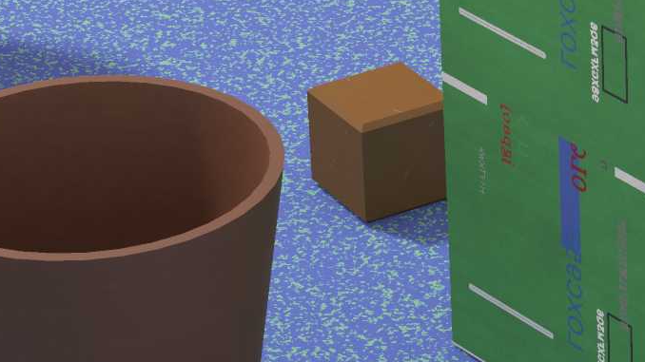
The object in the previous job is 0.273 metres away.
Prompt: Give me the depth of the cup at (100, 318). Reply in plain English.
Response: The z-distance from the camera to the cup at (100, 318) is 0.868 metres.

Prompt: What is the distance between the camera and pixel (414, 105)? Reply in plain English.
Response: Along the camera's viewing axis, pixel (414, 105) is 1.023 metres out.

